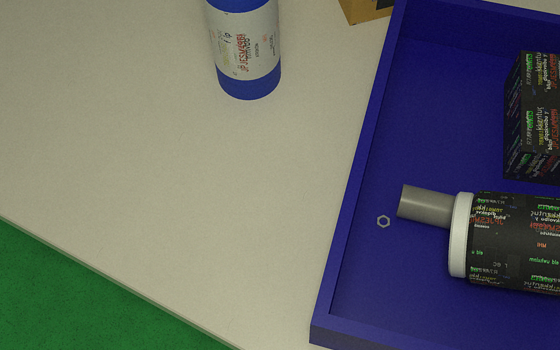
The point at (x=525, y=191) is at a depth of 0.676 meters.
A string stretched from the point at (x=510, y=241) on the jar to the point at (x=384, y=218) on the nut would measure 0.152 meters.
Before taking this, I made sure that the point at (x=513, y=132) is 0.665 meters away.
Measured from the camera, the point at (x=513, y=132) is 0.665 meters away.
